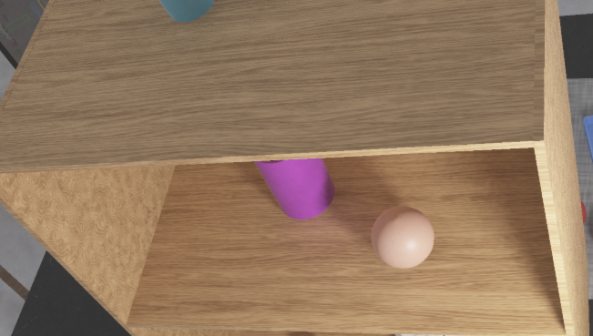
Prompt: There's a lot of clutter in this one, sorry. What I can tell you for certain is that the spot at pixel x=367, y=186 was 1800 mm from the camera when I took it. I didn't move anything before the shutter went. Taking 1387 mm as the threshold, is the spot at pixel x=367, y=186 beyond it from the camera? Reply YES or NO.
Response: YES

